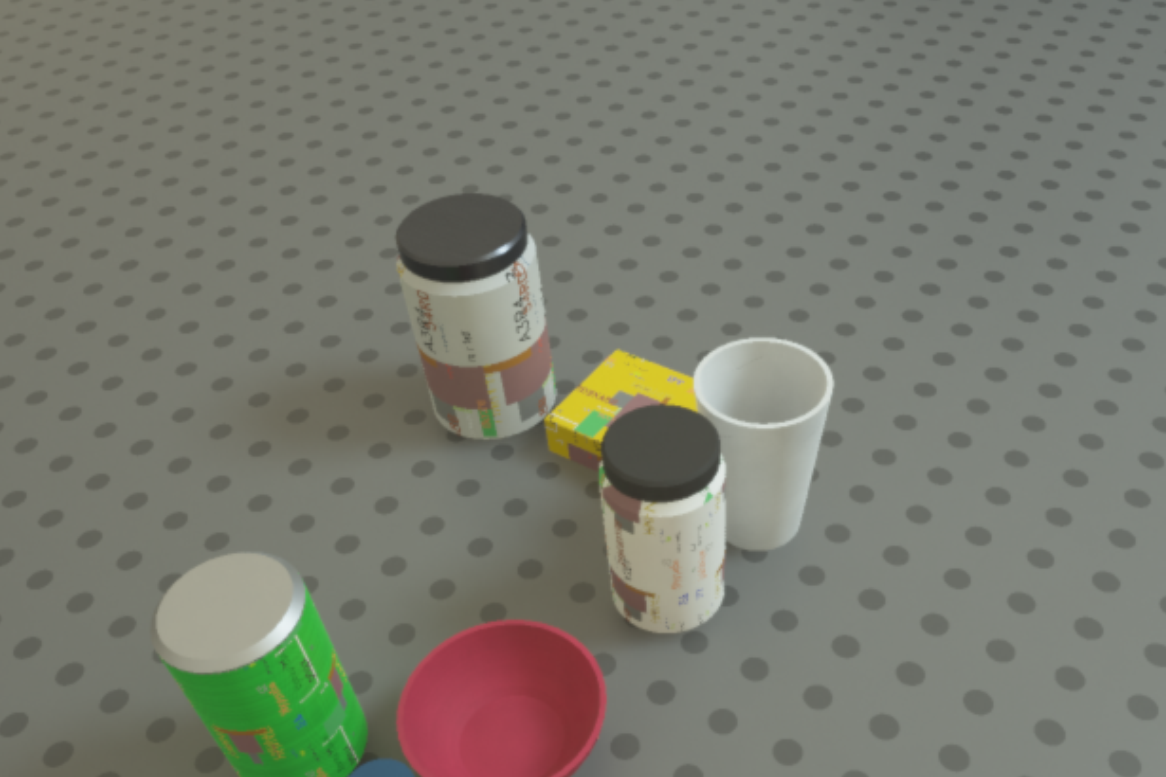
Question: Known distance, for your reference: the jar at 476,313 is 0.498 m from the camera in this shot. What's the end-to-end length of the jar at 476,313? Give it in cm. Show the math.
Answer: Depth = 49.8 cm (from the question)
Edge pixels: (450, 195), (510, 434)
Size in the image = √((510 - 450)² + (434 - 195)²) = 246 px
Focal length ≈ 1050 px
Actual size = depth · size in the image / focal length = 49.8 · 246 / 1050 = 11.7 cm
